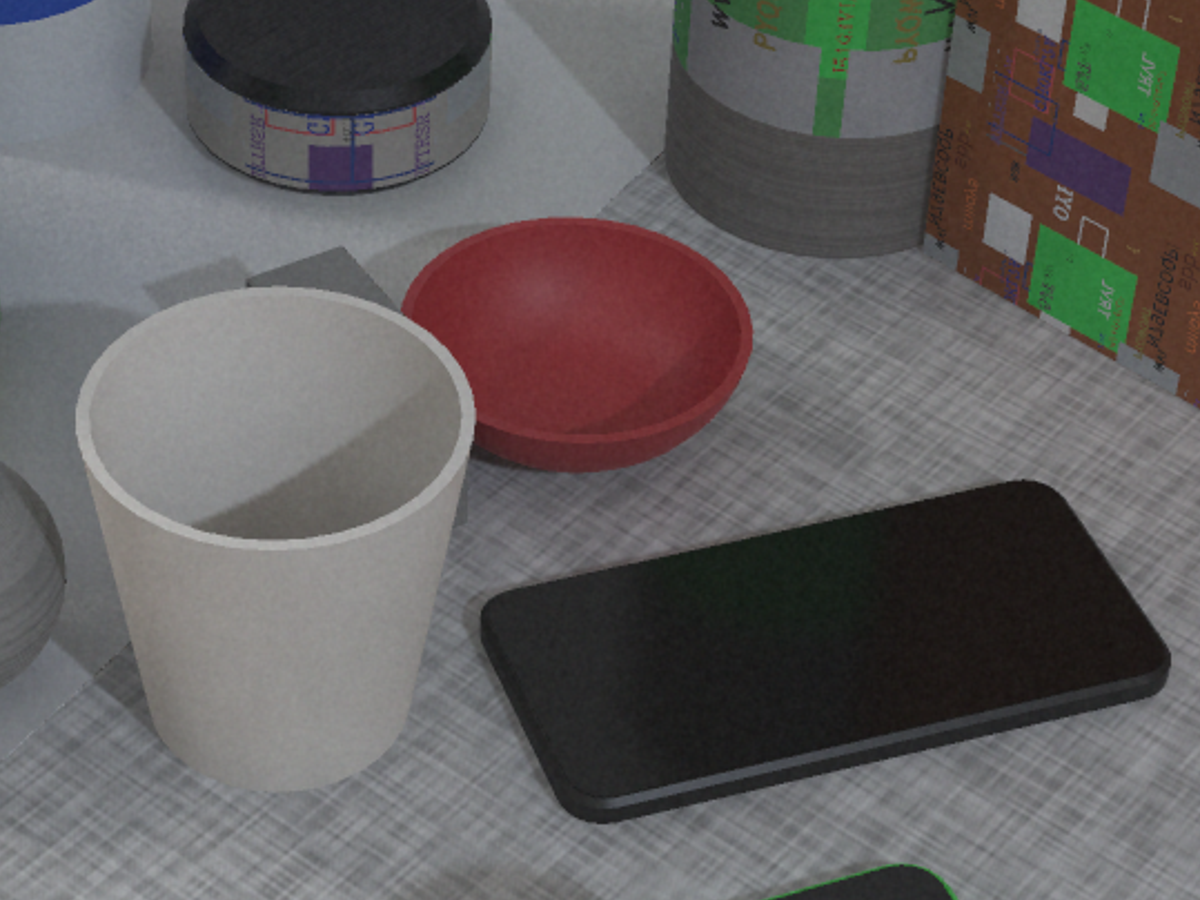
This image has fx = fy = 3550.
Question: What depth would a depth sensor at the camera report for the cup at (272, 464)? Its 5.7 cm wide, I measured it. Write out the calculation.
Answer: True size: about 5.7 cm (given)
Opposite edges: (117, 580), (459, 488)
Apparent size = sqrt((459 - 117)^2 + (580 - 488)^2) = 354 px
Depth = focal length * true size / apparent size = 3550 * 5.7 / 354 = 57.2 cm
